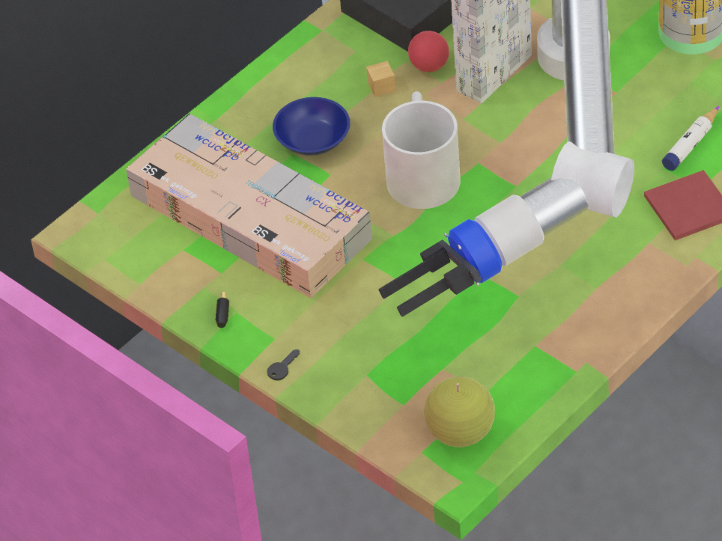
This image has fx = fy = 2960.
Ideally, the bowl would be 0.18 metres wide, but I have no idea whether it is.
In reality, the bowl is 0.08 metres wide.
